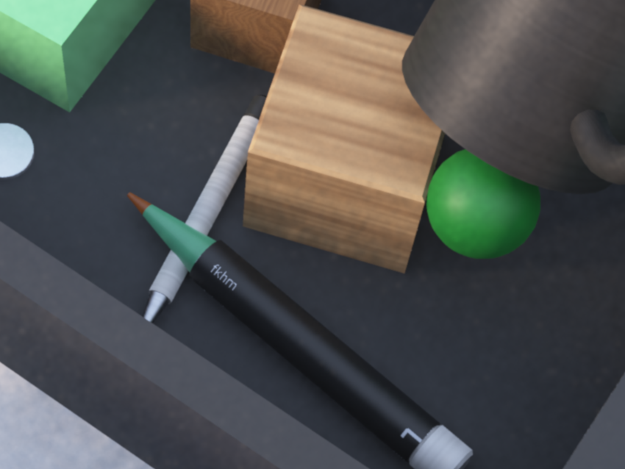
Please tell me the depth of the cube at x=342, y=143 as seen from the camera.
492 millimeters
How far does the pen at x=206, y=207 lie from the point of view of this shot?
530 millimeters
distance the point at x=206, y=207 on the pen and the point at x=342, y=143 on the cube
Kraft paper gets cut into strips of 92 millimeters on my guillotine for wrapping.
58 millimeters
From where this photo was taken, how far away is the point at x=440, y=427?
500 millimeters
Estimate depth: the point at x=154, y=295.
517 millimeters
